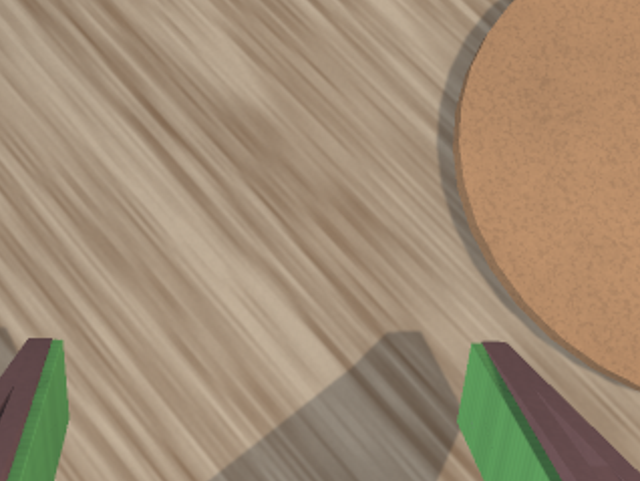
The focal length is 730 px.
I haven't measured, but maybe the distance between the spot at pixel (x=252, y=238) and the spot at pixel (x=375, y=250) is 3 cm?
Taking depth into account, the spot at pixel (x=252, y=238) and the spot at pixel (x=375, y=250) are 2 cm apart.
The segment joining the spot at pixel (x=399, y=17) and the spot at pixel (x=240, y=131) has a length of 4 cm.
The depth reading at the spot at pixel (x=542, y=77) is 14 cm.
